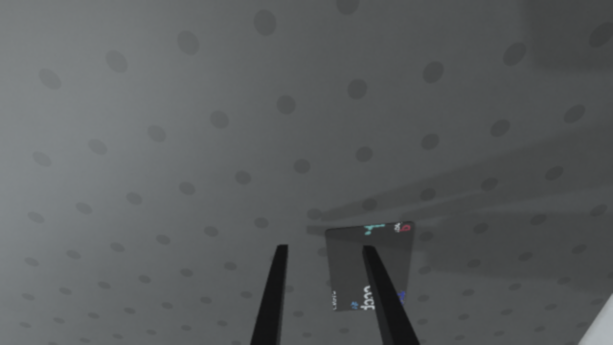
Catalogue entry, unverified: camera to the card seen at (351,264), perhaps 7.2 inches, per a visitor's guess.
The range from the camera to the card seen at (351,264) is 6.2 inches.
